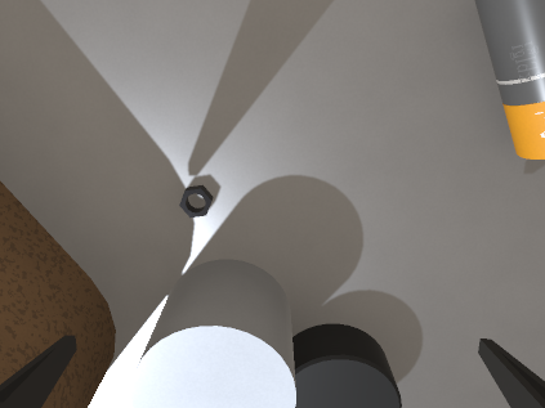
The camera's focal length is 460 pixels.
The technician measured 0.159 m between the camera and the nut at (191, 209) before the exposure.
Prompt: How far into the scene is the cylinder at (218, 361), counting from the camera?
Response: The depth is 0.129 m.

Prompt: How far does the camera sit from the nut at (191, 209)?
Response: 0.159 m.

